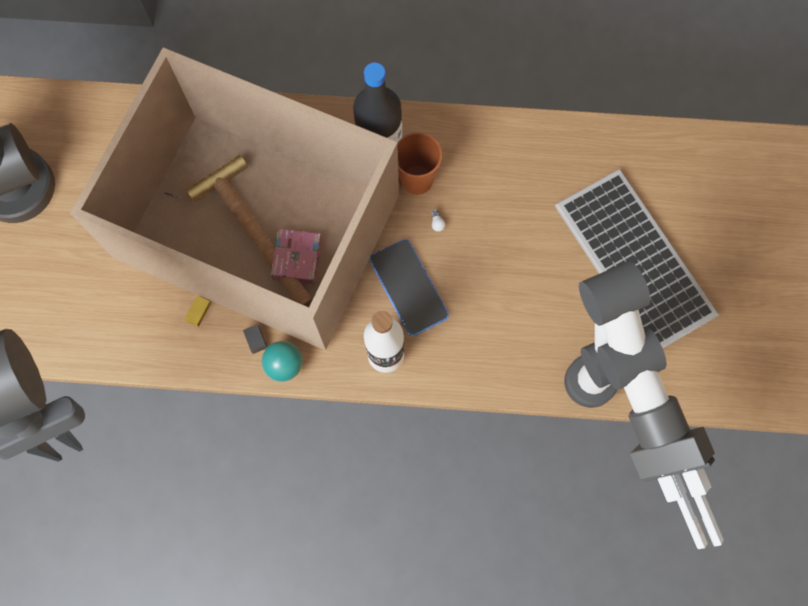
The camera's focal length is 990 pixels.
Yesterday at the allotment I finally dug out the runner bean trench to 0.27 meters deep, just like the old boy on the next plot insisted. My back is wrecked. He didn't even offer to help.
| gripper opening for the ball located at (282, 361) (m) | 0.07 |
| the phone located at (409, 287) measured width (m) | 0.07 |
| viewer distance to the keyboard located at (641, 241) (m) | 1.67 |
